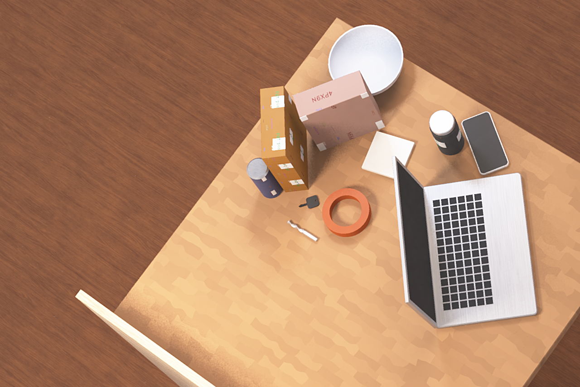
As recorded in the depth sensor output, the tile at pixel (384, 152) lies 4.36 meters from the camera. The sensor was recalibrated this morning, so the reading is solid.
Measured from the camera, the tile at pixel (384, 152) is 4.36 meters away.
